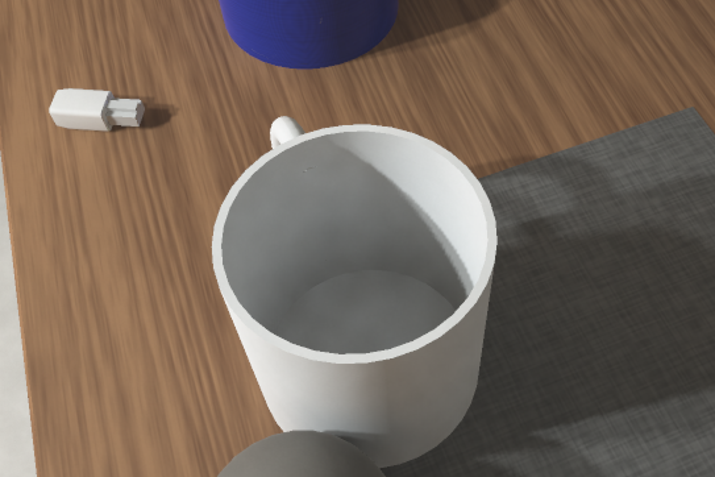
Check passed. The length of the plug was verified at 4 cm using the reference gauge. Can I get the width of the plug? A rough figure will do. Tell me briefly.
2 cm
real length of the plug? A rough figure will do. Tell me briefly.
4 cm, as you mentioned.
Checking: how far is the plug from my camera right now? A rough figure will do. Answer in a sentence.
That's 37 cm.
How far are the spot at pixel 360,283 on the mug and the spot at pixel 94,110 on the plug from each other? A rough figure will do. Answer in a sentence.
It comes to 15 cm.
